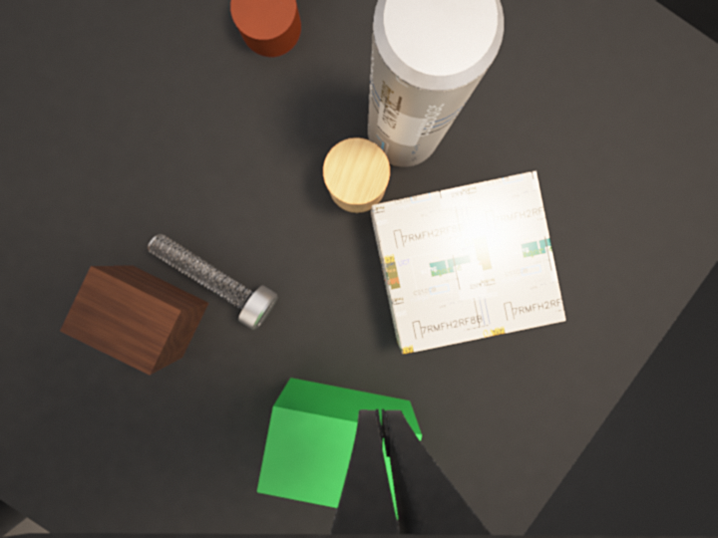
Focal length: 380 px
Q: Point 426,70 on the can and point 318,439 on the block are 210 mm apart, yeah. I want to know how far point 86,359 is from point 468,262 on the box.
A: about 296 mm
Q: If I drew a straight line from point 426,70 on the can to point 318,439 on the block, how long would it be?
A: 210 mm
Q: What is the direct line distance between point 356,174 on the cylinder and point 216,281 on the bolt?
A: about 124 mm
